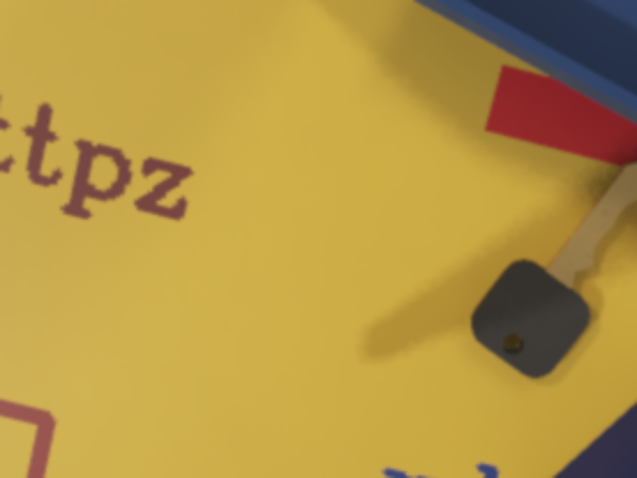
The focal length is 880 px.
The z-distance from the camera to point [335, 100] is 16 cm.
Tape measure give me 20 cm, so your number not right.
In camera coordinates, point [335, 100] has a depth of 20 cm.
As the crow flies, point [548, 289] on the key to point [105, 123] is 11 cm.
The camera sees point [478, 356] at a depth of 21 cm.
